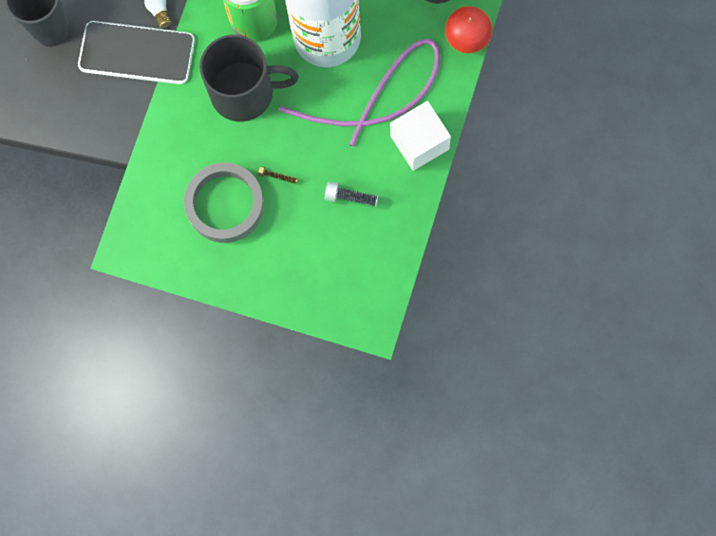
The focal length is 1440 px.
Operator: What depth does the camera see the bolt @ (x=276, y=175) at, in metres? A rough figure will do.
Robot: Around 1.8m.
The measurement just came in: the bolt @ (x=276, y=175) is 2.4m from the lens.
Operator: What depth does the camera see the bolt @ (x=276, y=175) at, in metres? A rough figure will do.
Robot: Depth: 2.4m.
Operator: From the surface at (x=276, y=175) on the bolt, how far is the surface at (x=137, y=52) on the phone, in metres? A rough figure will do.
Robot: I get 0.3m.
